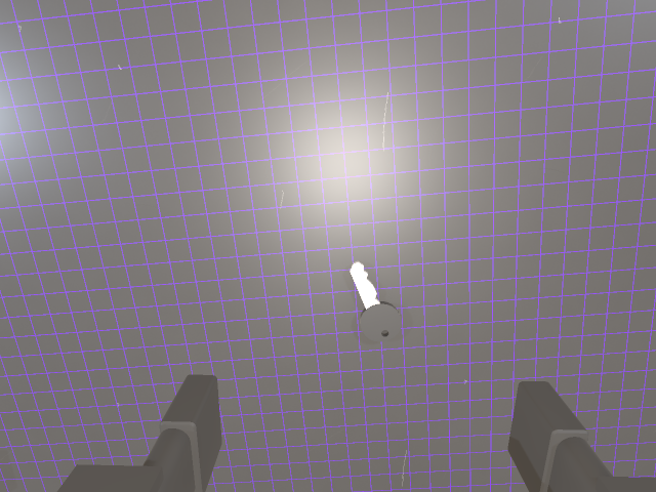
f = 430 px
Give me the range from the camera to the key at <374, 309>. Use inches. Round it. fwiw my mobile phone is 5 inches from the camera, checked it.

9 inches

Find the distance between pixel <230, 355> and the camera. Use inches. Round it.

9 inches

